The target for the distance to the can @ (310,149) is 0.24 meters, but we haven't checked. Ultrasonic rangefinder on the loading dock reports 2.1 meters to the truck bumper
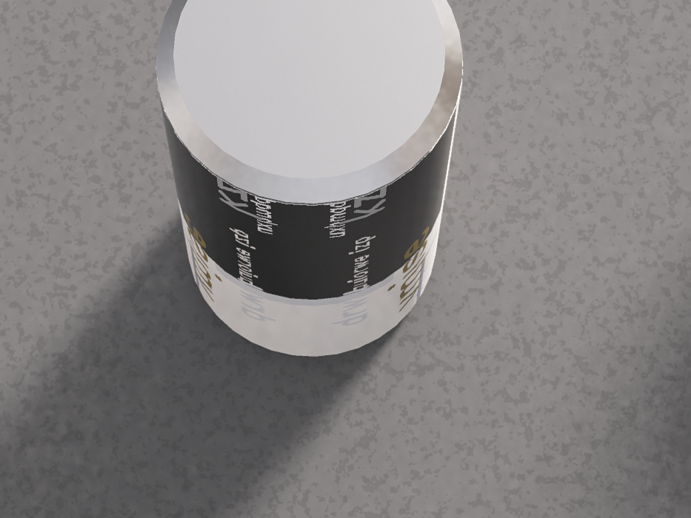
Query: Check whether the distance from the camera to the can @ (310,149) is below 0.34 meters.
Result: nope
